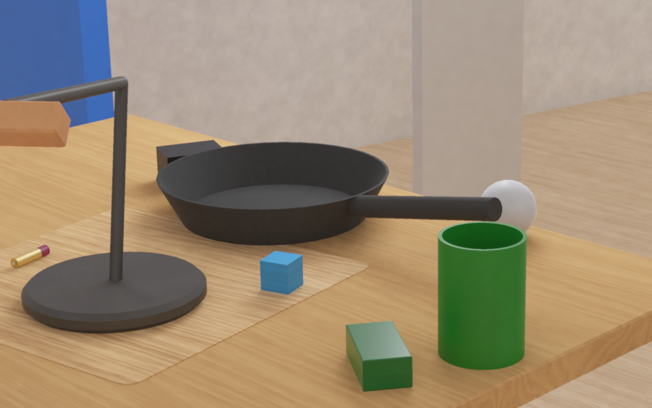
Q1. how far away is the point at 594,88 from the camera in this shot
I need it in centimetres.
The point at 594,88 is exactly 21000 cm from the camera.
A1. Roughly 536 cm. The 21000 cm figure must have the wrong number or unit.

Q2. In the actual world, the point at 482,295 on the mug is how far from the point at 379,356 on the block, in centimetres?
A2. around 9.3 cm

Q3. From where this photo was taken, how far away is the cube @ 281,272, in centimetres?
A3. around 131.3 cm

